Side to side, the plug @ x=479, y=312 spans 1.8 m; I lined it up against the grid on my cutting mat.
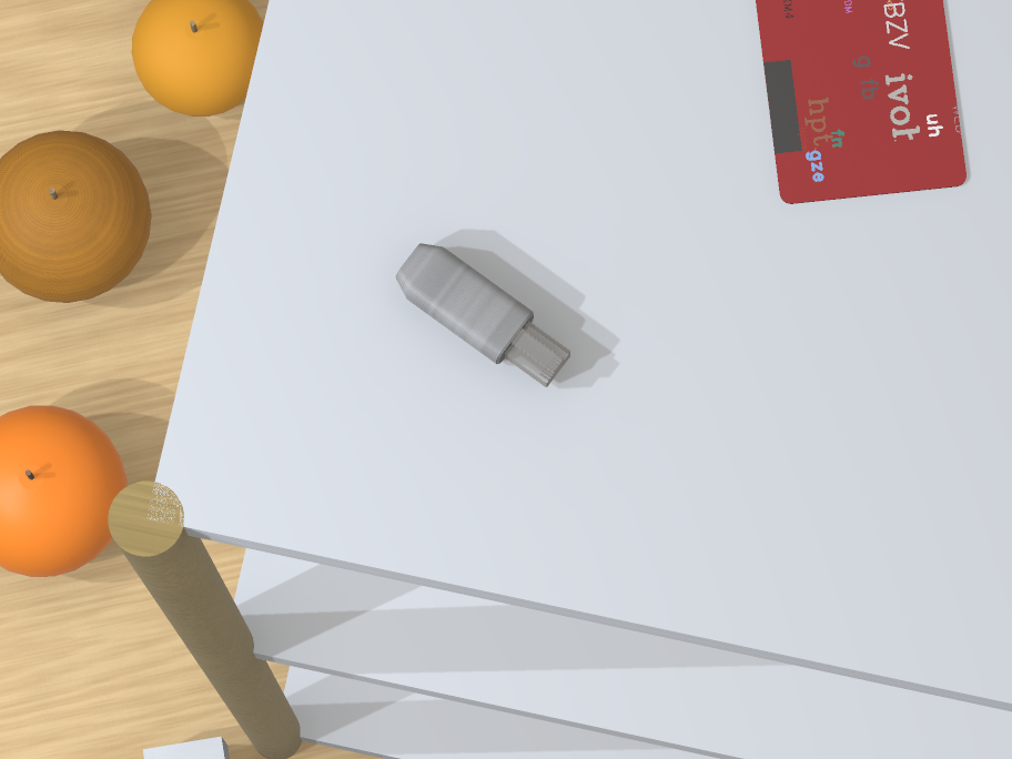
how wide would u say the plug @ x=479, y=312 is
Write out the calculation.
1.8 m can't be right, so I'll go by the picture.
Depth ≈ 106.5 cm
Edge pixels: (465, 340), (501, 289)
Span in the image = √((501 − 465)² + (340 − 289)²) = 62 px
Focal length ≈ 3750 px
Physical span = depth × span in the image / focal length = 106.5 × 62 / 3750 = 1.8 cm
